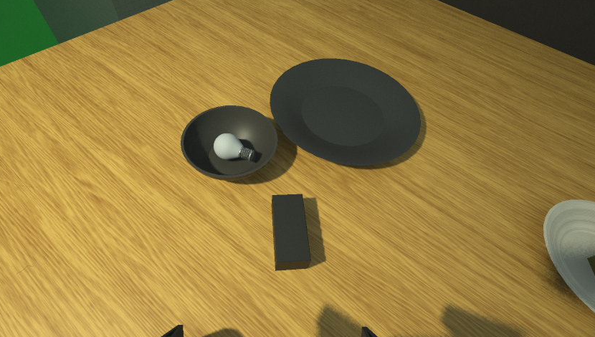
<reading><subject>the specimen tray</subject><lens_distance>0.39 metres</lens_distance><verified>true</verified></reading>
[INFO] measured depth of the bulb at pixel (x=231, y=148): 0.339 metres
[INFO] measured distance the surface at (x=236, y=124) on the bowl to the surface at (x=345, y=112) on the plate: 0.157 metres
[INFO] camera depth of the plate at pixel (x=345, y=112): 0.43 metres
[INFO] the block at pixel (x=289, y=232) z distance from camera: 0.292 metres
